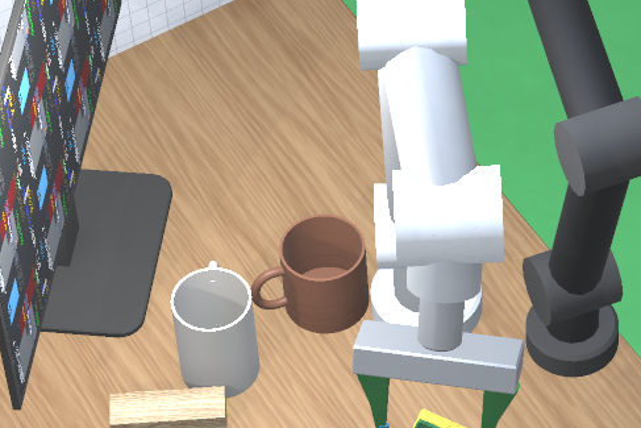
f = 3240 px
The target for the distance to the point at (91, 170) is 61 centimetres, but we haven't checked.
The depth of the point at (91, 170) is 351 centimetres.
